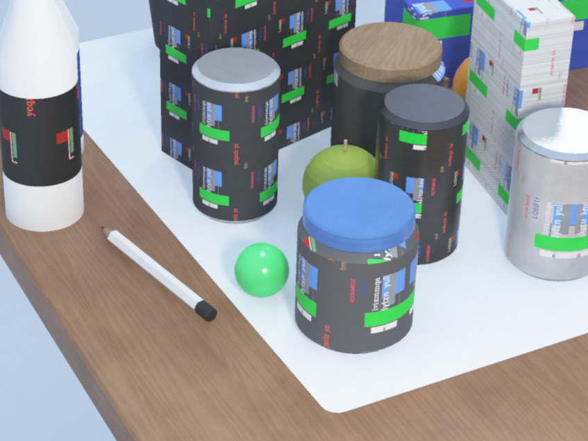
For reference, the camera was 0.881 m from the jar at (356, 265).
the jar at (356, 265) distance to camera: 0.881 m
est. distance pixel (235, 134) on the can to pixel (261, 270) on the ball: 0.089 m
